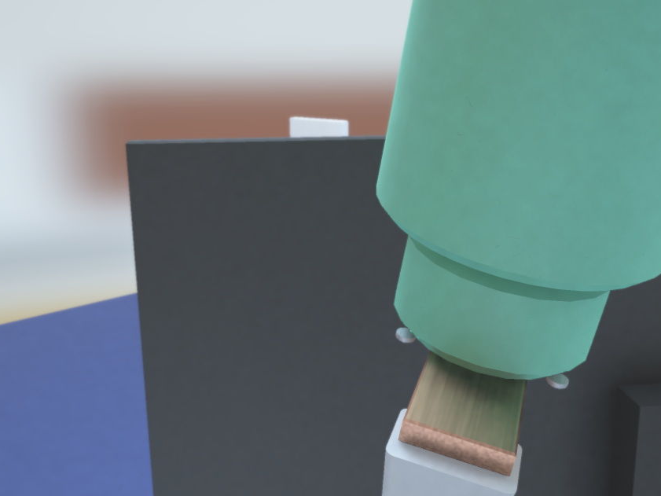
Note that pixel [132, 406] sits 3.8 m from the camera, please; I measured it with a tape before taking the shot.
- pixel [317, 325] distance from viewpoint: 0.449 m
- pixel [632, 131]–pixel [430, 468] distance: 0.092 m
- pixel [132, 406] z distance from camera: 3.8 m
